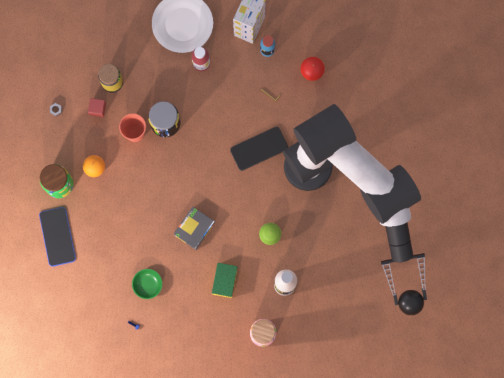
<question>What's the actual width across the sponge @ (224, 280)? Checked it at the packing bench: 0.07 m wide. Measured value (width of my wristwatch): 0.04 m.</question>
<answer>0.07 m</answer>
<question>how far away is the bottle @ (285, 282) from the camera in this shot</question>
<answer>4.03 m</answer>
